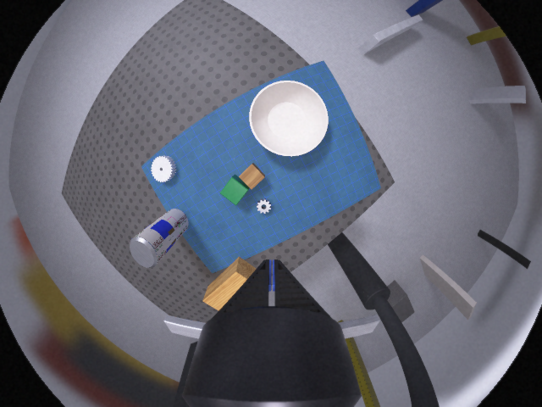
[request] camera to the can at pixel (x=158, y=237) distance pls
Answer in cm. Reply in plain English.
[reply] Maybe 22.6 cm.
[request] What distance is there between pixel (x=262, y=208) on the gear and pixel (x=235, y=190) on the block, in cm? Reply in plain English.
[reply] Straight line: 6.2 cm.
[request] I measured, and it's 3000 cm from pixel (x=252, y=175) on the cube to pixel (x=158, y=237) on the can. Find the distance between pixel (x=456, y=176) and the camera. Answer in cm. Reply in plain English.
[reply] Looks like 104.2 cm.
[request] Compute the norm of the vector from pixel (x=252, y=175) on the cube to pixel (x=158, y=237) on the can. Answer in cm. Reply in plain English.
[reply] That 3000 cm doesn't fit this picture. I'd estimate 17.5 cm.
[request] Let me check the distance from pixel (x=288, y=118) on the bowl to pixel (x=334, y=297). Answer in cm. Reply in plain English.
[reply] Somewhere around 148.9 cm.
